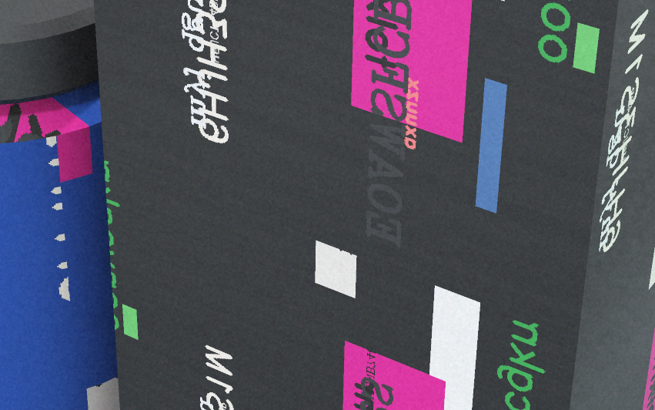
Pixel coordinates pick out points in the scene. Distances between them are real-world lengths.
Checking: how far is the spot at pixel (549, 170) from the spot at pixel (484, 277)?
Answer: 23 mm
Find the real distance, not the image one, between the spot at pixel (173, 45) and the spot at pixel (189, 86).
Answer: 7 mm
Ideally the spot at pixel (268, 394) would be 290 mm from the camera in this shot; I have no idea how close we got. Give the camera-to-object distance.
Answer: 304 mm
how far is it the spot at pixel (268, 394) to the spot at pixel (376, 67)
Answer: 72 mm
